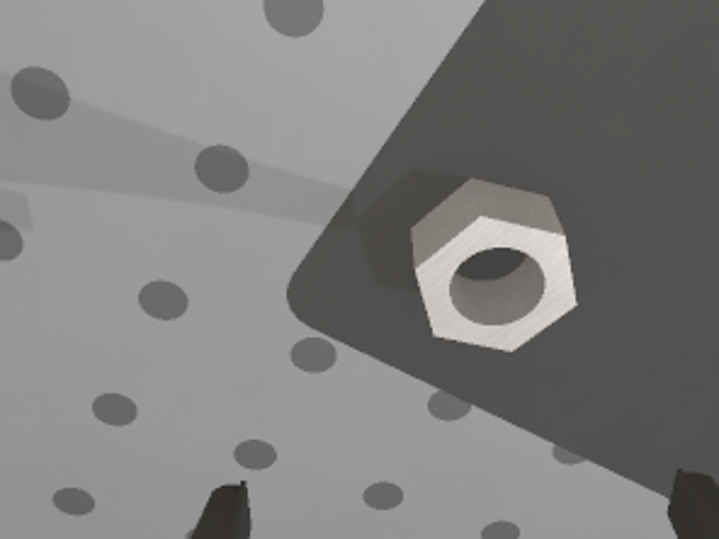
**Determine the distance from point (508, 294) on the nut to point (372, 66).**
About 7.4 cm.

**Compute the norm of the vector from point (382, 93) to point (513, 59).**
About 3.4 cm.

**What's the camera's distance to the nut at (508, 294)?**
About 21 cm.

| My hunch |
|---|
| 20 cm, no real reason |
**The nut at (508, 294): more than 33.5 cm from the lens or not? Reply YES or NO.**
NO.

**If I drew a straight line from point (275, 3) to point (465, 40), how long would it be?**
About 4.6 cm.

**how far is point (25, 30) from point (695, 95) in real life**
About 16.6 cm.

